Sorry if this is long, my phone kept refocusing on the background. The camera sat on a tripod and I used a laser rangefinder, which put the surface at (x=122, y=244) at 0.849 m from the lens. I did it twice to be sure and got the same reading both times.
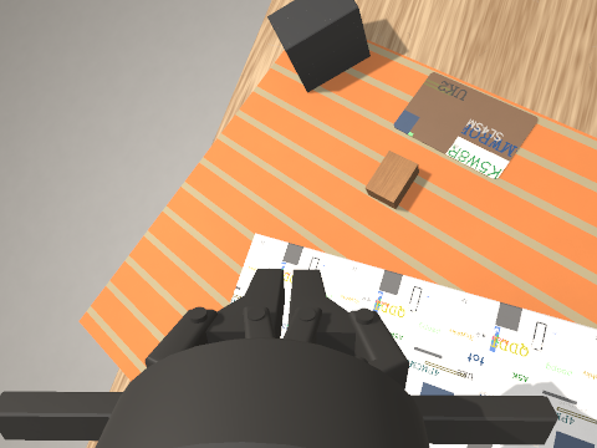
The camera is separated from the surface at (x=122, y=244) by 0.849 m.
